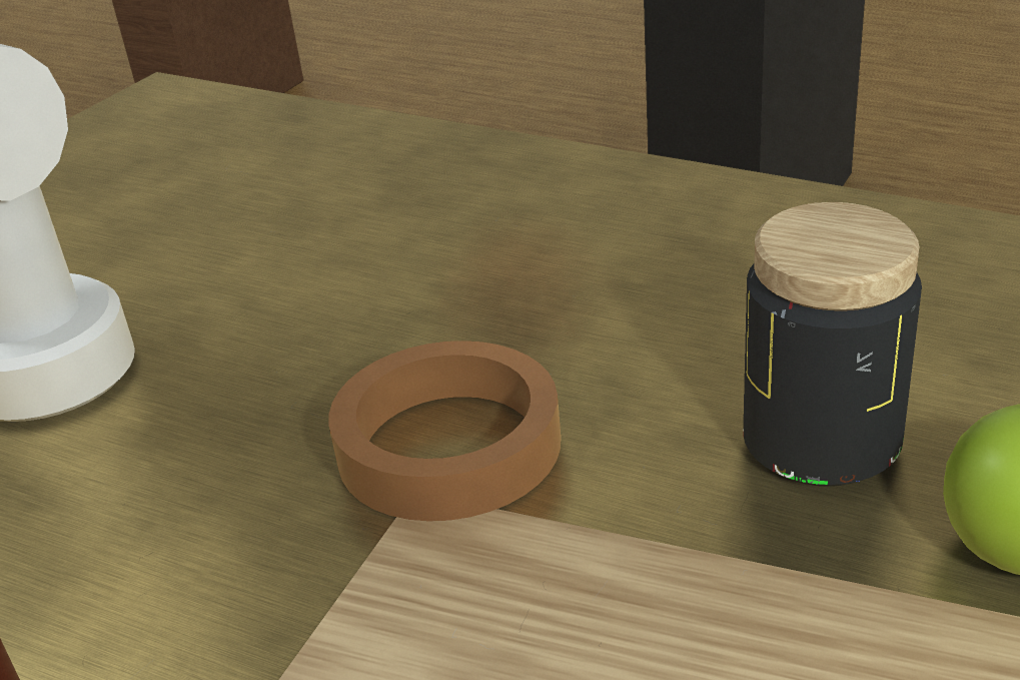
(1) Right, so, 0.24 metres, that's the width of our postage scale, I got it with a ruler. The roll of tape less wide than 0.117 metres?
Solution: yes
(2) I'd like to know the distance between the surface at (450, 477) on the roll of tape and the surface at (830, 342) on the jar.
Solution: 0.162 metres
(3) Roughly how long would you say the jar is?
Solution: 0.117 metres
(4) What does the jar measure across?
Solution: 0.068 metres
